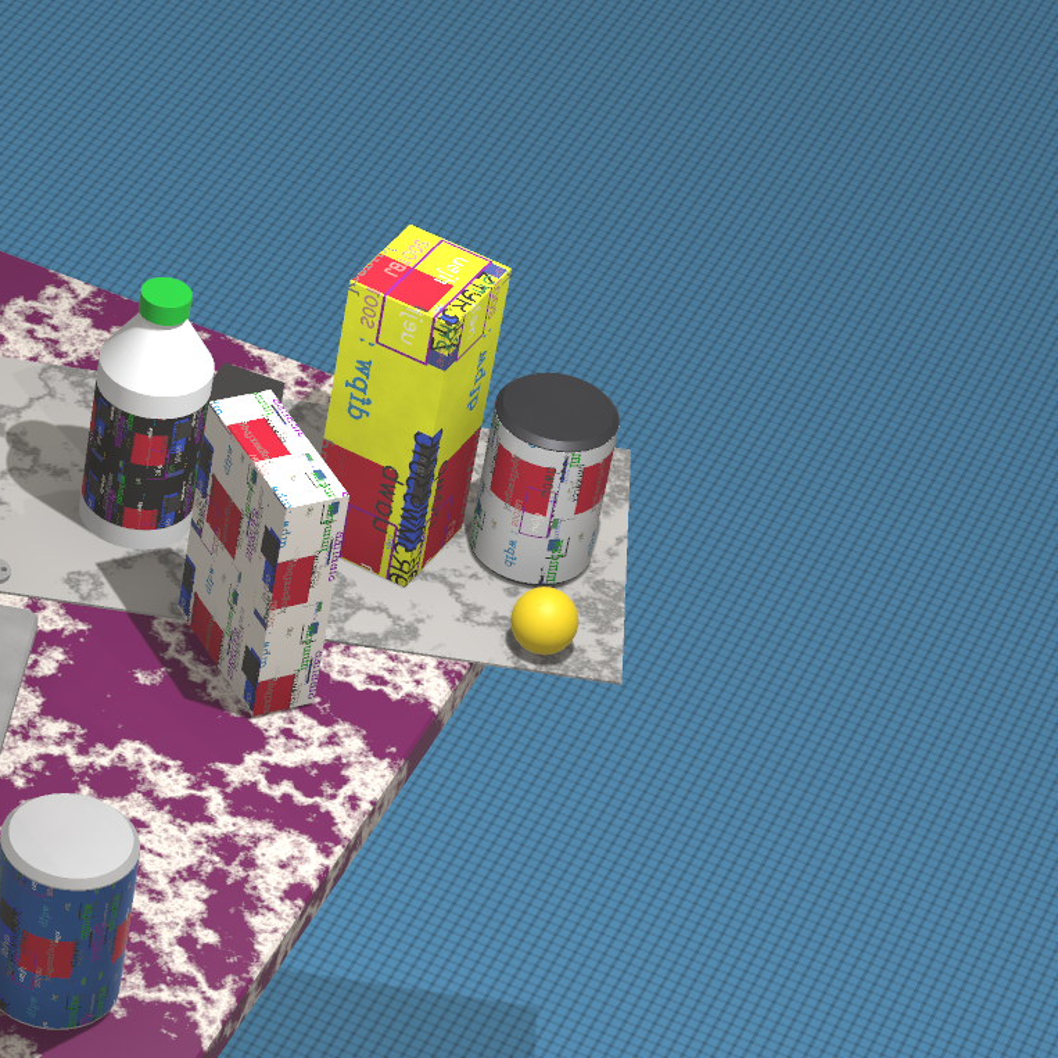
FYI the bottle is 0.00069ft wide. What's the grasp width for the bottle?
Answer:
That 0.00069ft doesn't fit this picture. I'd estimate 0.2ft.
